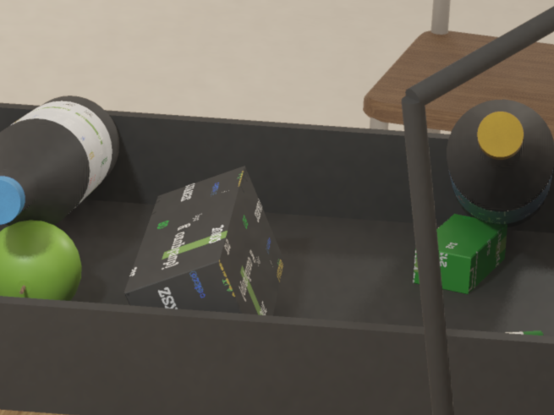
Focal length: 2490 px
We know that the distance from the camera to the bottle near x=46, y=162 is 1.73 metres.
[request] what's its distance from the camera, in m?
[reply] 1.73 metres.
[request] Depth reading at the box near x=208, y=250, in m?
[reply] 1.63 metres.
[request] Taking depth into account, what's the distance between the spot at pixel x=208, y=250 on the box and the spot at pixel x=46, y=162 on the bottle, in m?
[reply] 0.16 metres.
